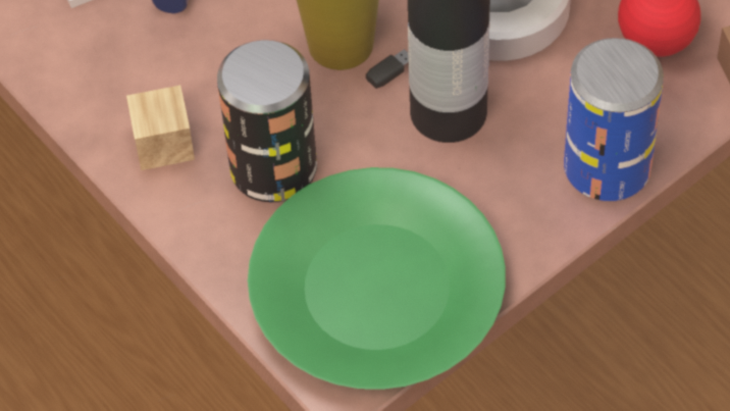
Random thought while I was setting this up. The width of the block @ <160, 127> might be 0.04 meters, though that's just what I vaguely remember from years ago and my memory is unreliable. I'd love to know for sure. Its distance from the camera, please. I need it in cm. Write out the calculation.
True span ≈ 4.1 cm
Edges: (133, 133), (187, 122)
Span in pixels = √((187 − 133)² + (133 − 122)²) = 55 px
Focal length ≈ 2080 px
Depth = focal length × true span ÷ span in pixels = 2080 × 4.1 ÷ 55 = 155.1 cm
